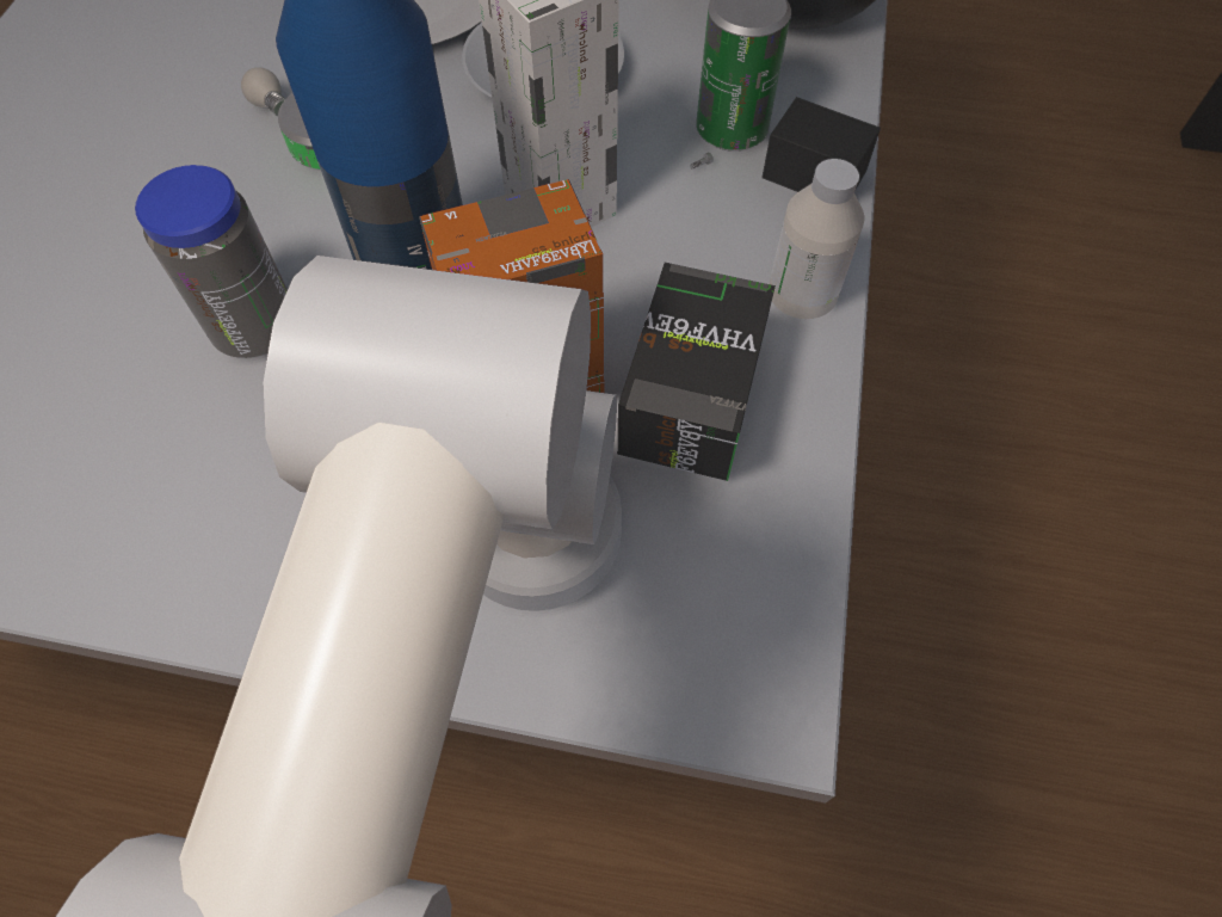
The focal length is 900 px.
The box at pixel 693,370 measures 0.081 meters across.
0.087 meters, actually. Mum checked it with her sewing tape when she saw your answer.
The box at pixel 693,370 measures 0.087 meters across.
